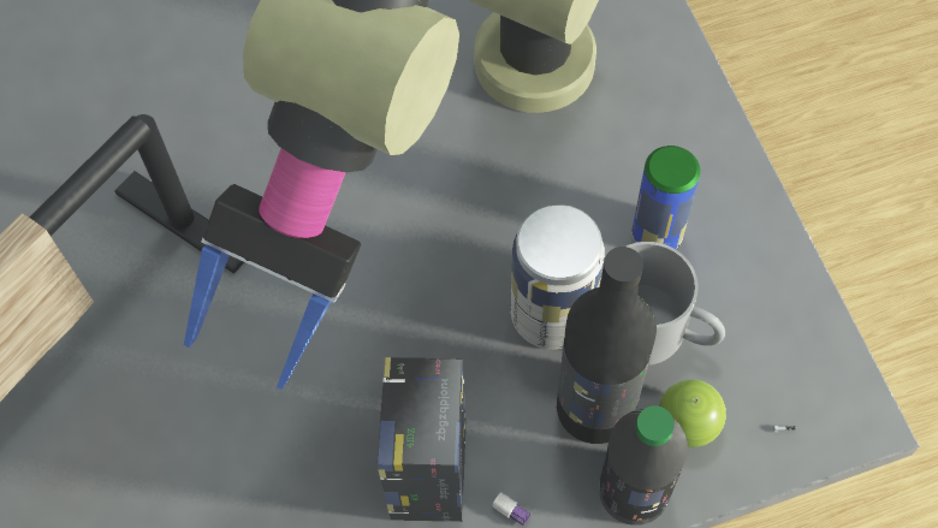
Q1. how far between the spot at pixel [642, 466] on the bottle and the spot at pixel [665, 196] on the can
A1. 27.2 centimetres

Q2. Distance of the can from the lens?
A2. 121.5 centimetres

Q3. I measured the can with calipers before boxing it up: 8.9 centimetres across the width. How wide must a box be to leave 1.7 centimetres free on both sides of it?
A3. 12.3 centimetres

